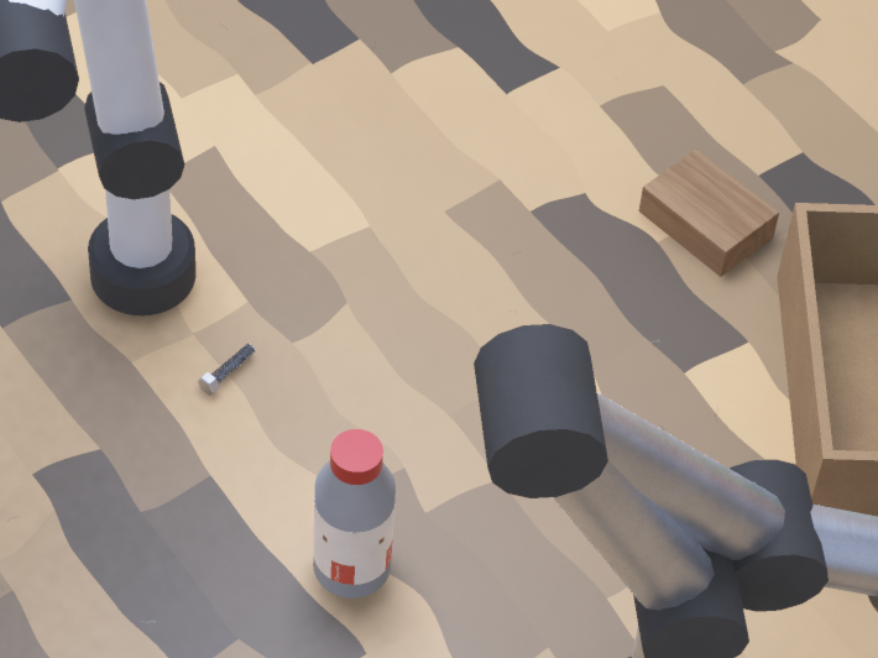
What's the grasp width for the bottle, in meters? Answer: 0.05 m
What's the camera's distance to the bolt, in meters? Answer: 1.63 m
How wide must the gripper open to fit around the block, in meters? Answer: 0.08 m
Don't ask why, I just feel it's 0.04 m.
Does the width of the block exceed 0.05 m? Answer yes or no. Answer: yes
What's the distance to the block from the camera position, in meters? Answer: 1.7 m
